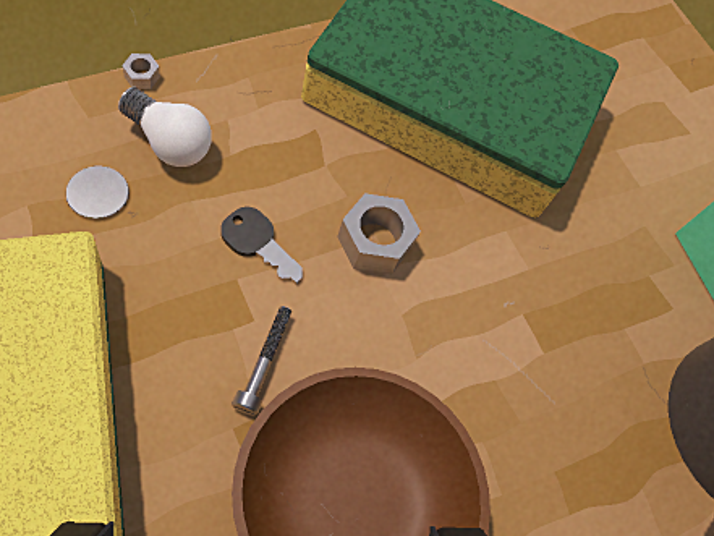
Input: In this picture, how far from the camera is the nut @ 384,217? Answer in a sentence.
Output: I'd estimate 277mm.
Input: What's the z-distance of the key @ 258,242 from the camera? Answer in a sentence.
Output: The camera is 267mm from the key @ 258,242.
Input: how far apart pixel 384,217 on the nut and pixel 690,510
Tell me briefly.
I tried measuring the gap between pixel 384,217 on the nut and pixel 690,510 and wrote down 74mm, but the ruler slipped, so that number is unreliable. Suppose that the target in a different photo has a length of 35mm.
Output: ~149mm
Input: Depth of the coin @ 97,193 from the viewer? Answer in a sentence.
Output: I'd say 265mm.
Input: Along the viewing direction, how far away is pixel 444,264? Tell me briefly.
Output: Roughly 280mm.
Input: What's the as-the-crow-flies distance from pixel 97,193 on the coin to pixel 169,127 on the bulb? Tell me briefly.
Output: Just about 38mm.
